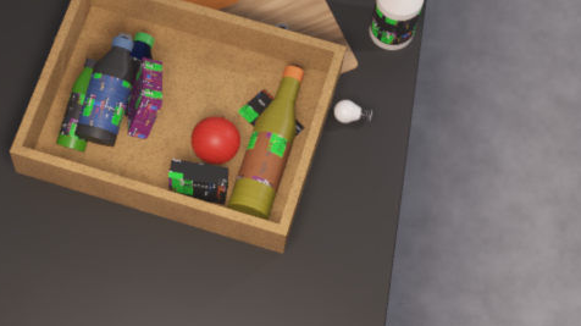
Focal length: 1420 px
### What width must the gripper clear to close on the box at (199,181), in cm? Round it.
8 centimetres

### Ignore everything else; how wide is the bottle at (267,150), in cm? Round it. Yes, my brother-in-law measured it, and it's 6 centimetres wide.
6 centimetres

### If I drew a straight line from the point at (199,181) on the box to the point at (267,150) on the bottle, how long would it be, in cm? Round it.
11 centimetres

